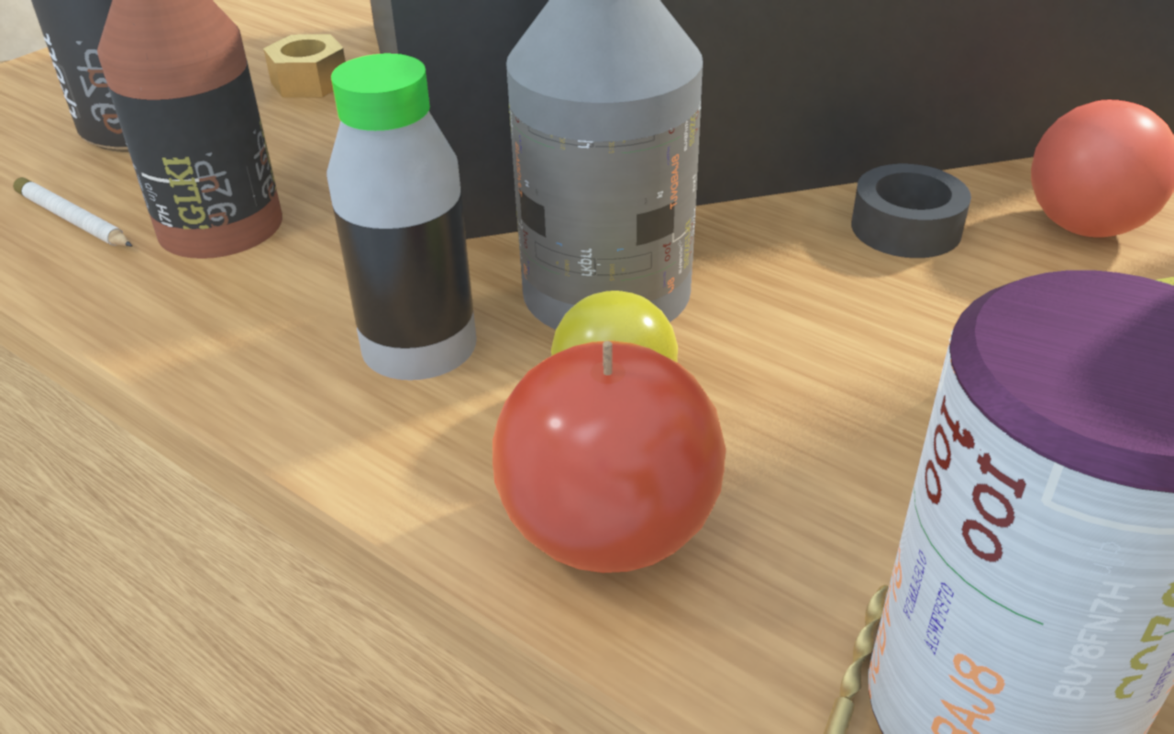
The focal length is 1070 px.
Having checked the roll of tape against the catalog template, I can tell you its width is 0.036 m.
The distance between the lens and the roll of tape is 0.35 m.
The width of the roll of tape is 0.036 m.
